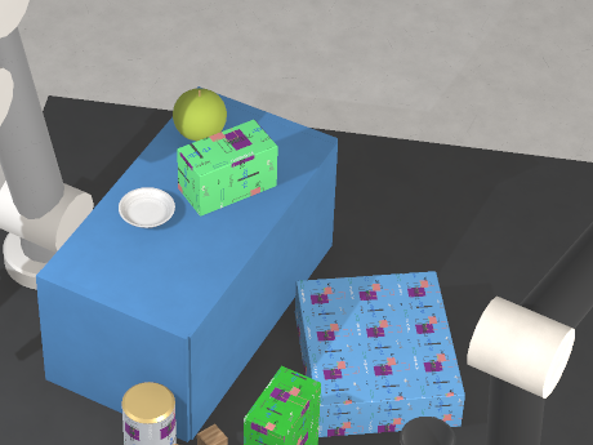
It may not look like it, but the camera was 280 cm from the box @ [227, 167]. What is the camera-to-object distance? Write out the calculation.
Depth = 280.0 cm (your figure)
No estimate is needed, so the answer is 280.0 cm.
